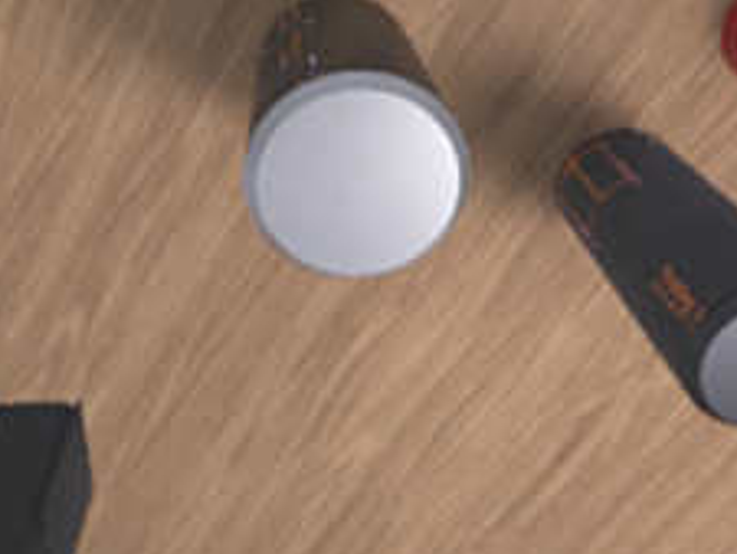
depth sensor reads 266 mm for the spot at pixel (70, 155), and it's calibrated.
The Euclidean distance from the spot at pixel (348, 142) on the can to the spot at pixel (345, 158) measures 4 mm.
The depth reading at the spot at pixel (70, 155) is 266 mm.
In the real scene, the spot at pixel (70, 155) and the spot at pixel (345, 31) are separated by 117 mm, point to point.
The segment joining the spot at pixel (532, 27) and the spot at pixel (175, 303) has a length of 156 mm.
